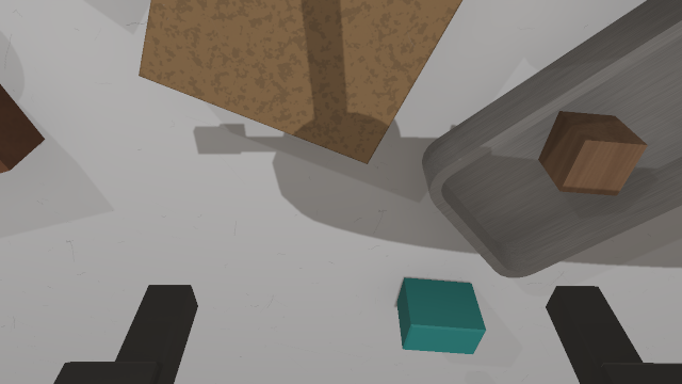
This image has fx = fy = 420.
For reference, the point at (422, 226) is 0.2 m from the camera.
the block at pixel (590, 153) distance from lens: 0.147 m.
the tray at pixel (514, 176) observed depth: 0.18 m.
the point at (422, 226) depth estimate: 0.2 m.
